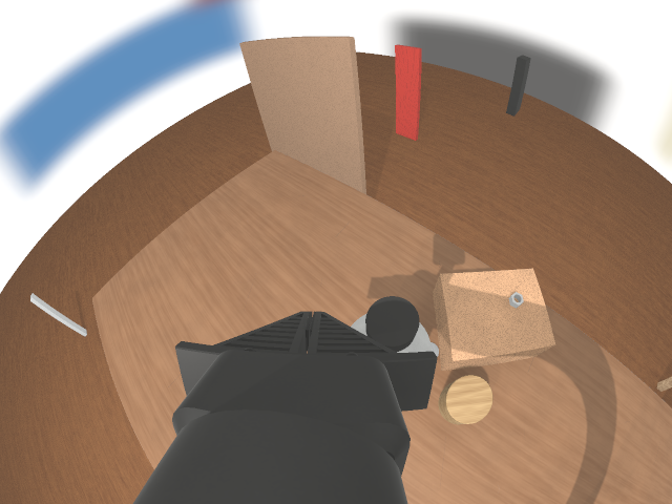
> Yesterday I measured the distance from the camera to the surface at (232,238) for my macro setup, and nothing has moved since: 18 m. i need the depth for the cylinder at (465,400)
approx. 9.4 inches
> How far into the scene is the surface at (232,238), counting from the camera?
It looks closer to 18.5 inches, so I'd double-check that 18 m.
